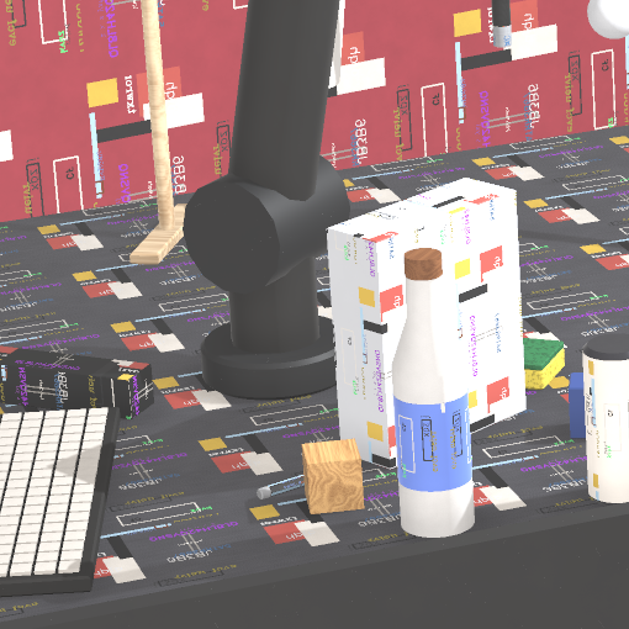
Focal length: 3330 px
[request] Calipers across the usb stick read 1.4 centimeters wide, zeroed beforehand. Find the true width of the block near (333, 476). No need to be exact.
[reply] Around 5 centimeters, I'd say.
